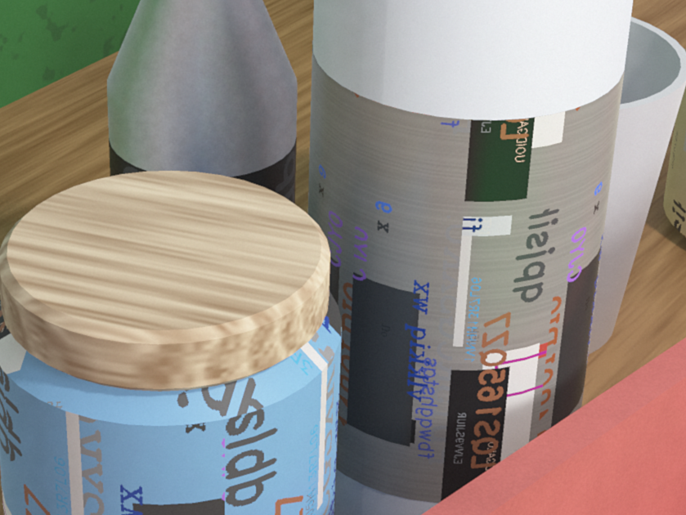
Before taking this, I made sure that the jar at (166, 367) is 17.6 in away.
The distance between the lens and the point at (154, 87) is 23.2 in.
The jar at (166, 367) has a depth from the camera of 17.6 in.
